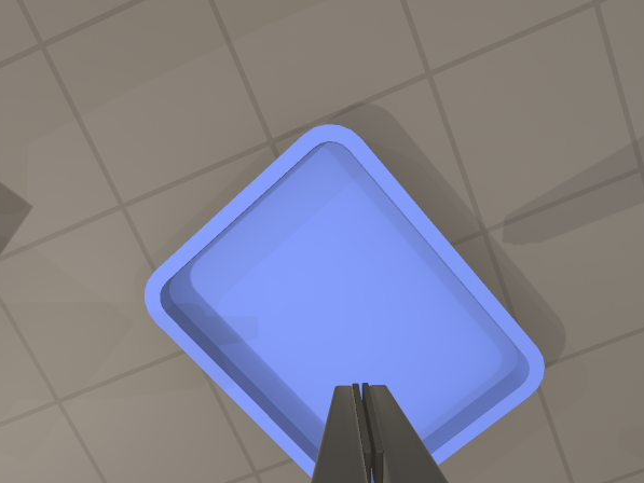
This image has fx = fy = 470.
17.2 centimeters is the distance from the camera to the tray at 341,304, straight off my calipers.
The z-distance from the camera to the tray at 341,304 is 17.2 centimeters.
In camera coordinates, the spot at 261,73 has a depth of 16.2 centimeters.
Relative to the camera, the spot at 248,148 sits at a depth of 16.6 centimeters.
